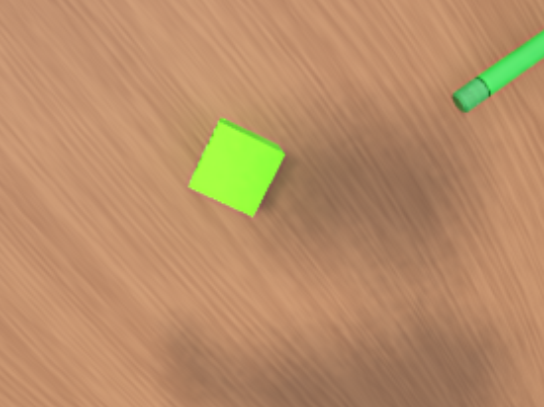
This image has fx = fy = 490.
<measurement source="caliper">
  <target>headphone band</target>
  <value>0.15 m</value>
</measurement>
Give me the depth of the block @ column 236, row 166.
That's 0.149 m.
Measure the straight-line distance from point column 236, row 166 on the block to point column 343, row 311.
The distance is about 0.078 m.
